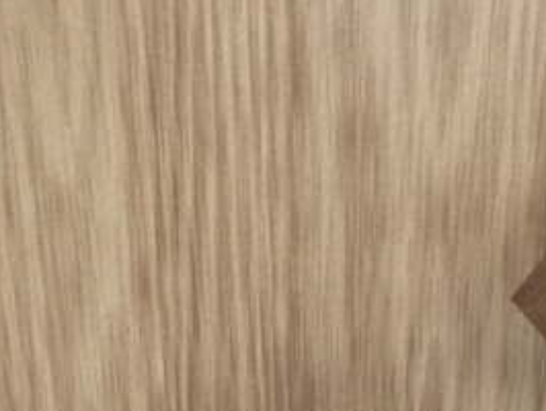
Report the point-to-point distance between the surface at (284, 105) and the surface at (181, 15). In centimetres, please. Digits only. 1.9
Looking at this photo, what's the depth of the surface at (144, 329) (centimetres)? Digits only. 13.3
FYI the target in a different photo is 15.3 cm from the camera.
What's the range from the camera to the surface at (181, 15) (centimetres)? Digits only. 11.6
